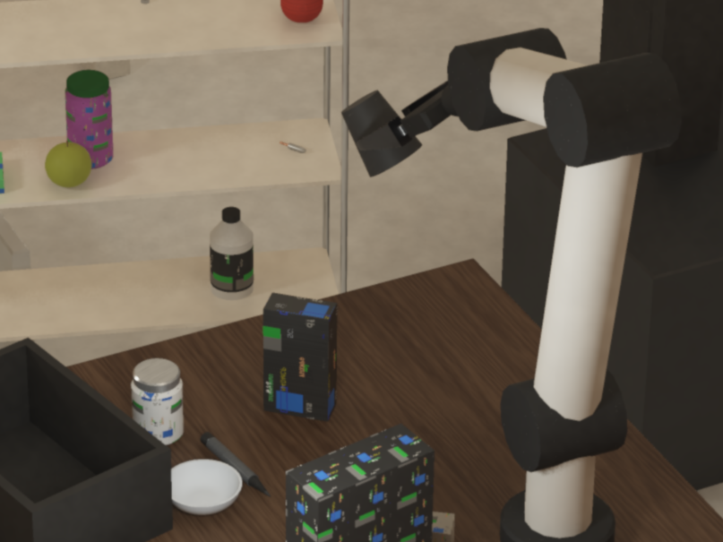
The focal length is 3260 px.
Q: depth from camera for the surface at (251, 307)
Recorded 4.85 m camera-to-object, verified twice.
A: No need to estimate: it's 4.85 m.
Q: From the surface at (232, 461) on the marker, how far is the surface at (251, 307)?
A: It comes to 1.1 m.
